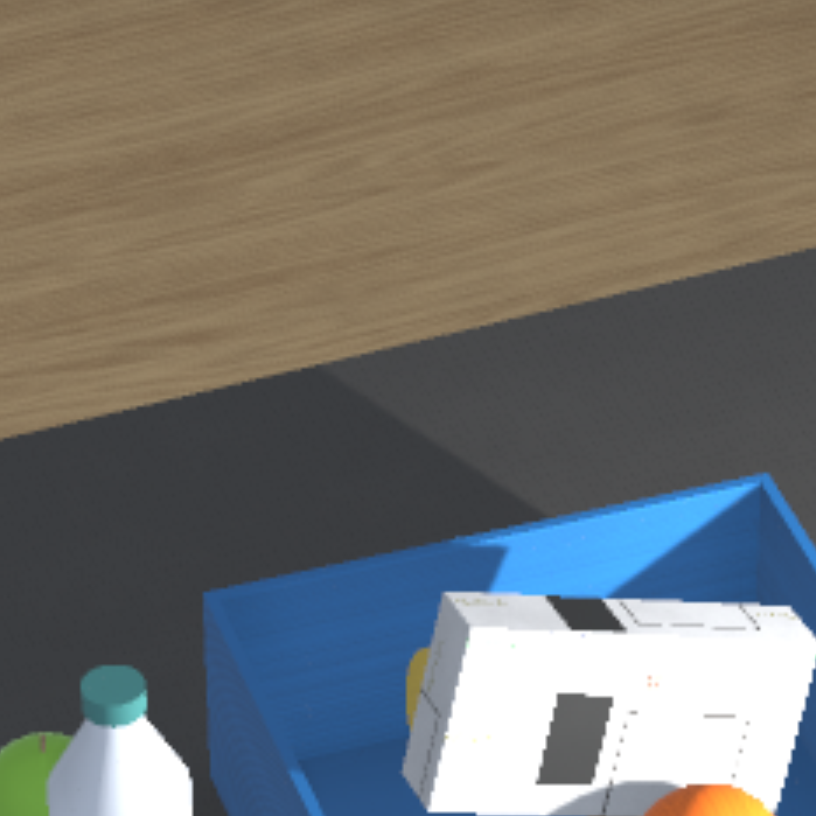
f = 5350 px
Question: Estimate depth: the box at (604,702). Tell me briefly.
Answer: Approximately 2.53 meters.

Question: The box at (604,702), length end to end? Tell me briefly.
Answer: Approximately 0.19 meters.

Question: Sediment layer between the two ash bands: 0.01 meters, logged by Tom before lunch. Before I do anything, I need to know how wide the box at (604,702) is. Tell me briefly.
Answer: roughly 0.1 meters

